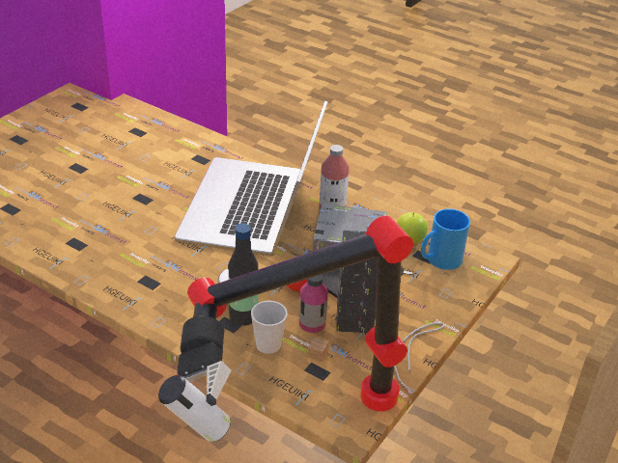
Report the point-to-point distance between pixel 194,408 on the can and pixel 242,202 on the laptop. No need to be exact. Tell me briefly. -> I get 80 centimetres.
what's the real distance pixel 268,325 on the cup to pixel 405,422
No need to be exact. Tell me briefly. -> 115 centimetres
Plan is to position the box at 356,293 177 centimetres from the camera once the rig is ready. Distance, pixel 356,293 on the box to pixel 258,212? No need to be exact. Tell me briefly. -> Looks like 45 centimetres.
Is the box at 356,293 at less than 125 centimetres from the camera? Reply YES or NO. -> NO.
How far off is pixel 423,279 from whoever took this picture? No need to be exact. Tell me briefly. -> About 196 centimetres.
